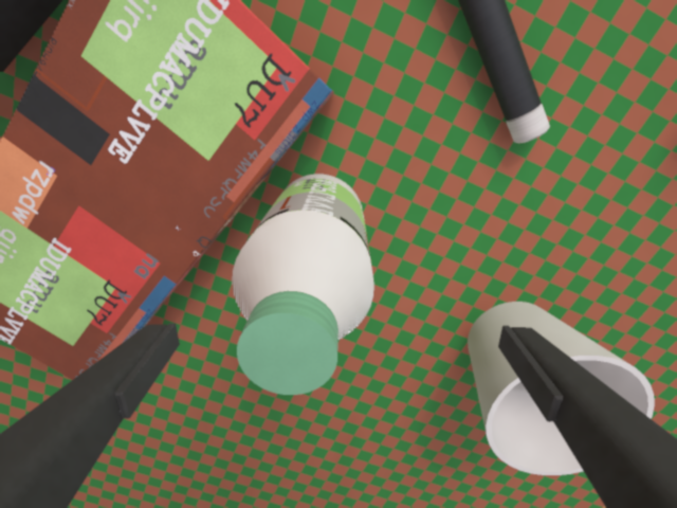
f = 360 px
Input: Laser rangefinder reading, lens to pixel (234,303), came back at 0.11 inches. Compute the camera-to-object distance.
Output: That 0.11 inches doesn't fit this picture. I'd estimate 10.3 inches.
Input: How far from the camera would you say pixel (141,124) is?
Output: 7.2 inches
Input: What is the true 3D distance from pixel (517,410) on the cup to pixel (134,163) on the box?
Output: 11.3 inches
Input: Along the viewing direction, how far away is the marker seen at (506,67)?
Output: 7.2 inches
